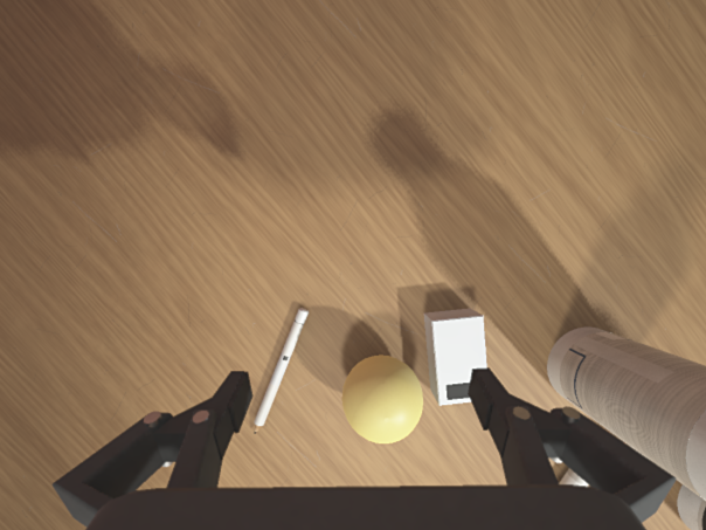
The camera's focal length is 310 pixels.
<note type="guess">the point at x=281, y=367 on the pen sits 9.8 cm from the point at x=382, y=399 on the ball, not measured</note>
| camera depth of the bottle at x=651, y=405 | 16.4 cm |
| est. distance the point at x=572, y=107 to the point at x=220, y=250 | 29 cm |
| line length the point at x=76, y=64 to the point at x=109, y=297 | 17.2 cm |
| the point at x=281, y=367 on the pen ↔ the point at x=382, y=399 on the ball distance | 8.7 cm |
